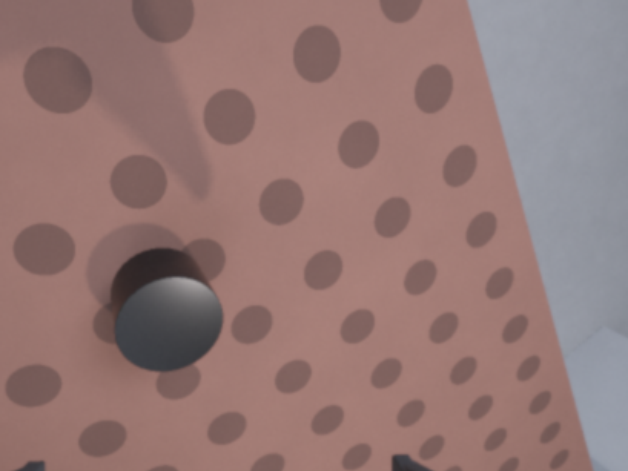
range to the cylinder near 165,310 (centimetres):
19.8
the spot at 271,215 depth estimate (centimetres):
25
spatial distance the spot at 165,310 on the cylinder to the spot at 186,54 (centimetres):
12.1
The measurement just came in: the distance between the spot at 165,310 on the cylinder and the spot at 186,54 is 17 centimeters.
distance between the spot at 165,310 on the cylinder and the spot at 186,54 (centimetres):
17
